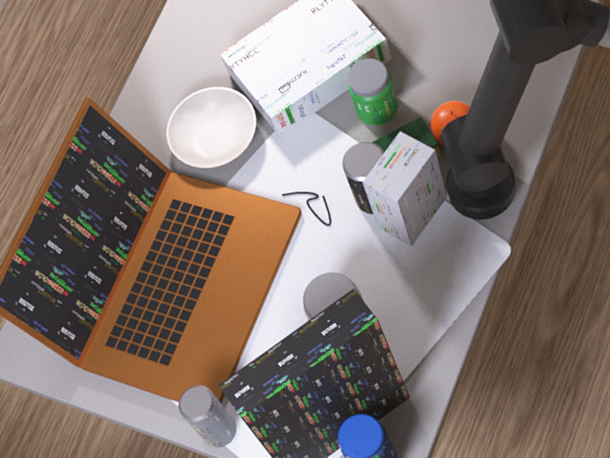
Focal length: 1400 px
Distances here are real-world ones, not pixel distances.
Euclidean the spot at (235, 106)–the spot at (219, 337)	41 cm
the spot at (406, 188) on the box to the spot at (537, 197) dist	100 cm
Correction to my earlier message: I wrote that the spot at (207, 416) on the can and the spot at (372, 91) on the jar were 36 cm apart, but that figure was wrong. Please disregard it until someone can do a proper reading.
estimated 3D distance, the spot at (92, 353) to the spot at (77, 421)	82 cm
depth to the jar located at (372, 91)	216 cm
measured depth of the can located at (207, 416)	195 cm
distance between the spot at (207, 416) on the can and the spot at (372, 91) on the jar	57 cm
